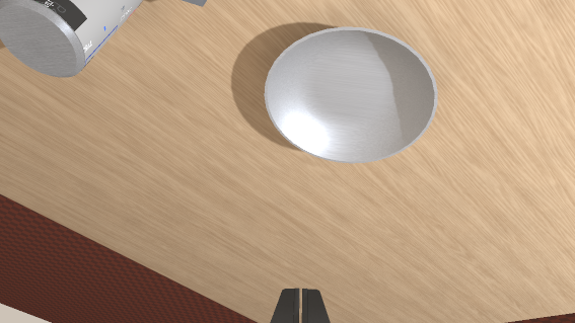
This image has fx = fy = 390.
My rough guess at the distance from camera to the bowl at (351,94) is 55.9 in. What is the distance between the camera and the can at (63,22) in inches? 11
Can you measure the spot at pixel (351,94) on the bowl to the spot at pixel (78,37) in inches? 10.2
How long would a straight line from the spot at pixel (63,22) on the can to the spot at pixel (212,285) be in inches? 27.7
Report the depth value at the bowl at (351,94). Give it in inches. 16.6
